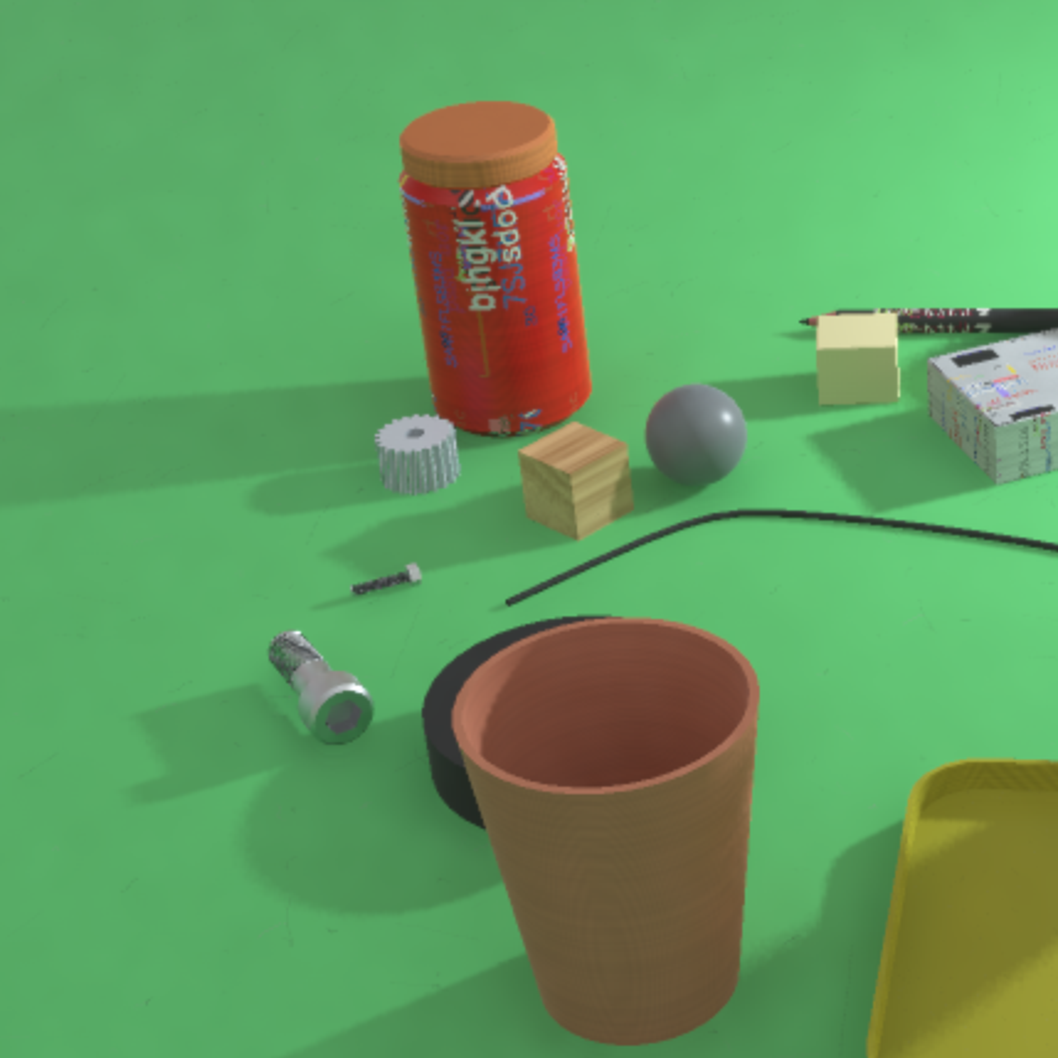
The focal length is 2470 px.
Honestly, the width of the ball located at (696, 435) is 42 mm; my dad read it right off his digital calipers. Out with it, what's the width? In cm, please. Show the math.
Physical span ≈ 4.2 cm (your figure)
No estimate is needed, so the answer is 4.2 cm.
